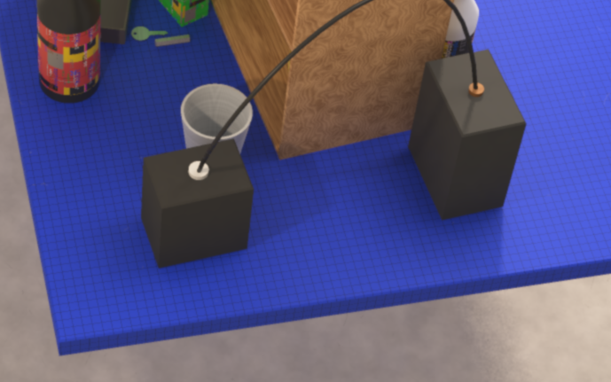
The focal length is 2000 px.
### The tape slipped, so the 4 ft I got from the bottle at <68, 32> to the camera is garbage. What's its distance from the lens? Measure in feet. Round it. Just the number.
7

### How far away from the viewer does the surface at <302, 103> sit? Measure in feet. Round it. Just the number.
7

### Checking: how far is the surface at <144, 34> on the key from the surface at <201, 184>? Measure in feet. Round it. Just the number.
1

